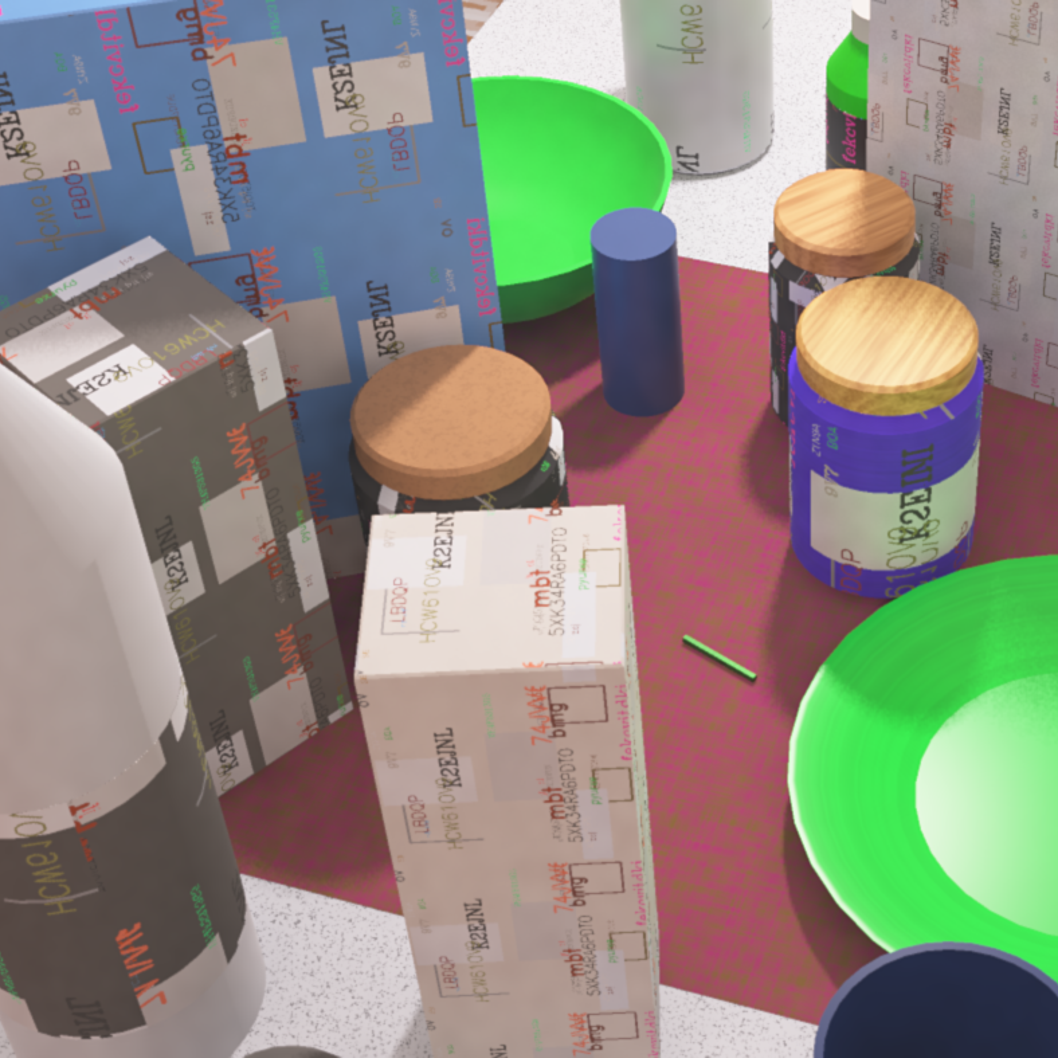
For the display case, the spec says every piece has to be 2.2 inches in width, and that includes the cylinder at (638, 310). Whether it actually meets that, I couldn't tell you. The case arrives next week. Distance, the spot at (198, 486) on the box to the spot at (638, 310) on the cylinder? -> about 10 inches
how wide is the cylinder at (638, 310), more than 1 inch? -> yes
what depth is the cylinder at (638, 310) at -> about 38.2 inches
